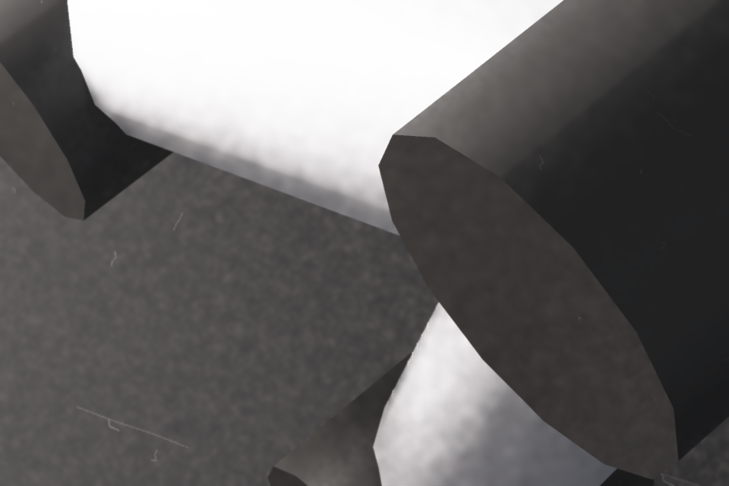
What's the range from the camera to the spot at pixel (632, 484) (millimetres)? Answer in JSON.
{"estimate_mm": 742}
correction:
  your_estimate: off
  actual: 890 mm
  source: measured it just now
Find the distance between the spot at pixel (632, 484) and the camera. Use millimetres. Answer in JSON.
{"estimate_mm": 890}
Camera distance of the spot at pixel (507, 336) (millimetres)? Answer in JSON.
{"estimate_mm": 568}
